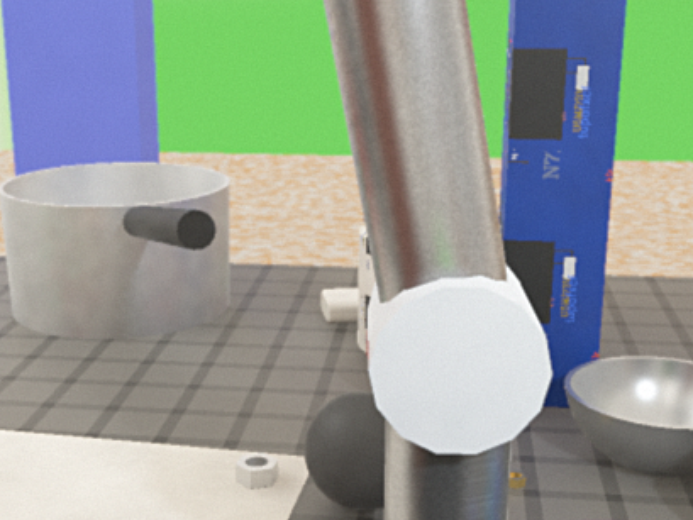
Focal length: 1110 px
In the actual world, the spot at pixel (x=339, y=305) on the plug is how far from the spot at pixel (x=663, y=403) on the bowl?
257 mm
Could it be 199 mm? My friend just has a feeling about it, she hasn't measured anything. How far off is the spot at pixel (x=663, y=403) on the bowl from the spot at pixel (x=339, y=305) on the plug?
257 mm
